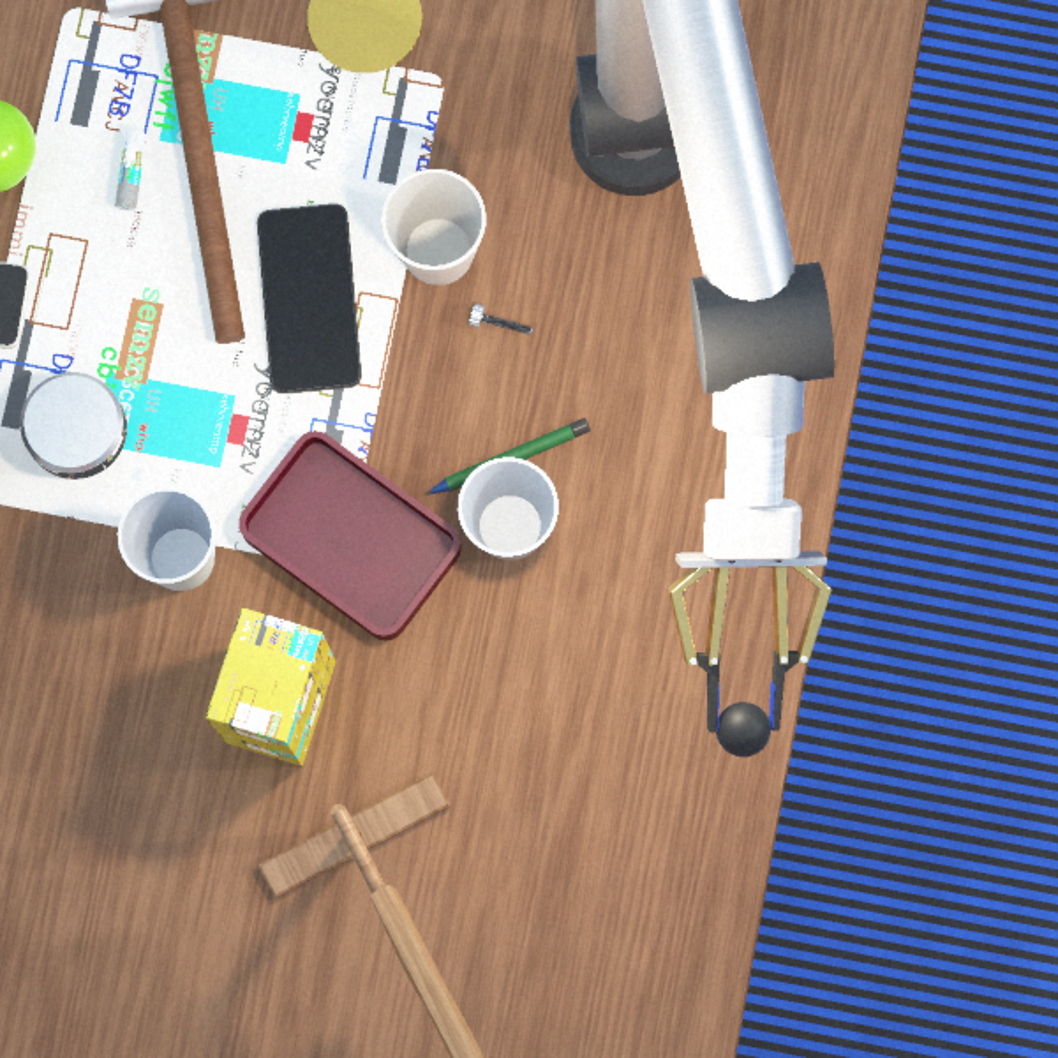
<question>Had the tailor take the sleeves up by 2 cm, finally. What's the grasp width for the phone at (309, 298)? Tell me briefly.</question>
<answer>Looks like 7 cm.</answer>
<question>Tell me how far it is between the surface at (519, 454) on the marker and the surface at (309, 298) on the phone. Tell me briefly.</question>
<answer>Roughly 22 cm.</answer>
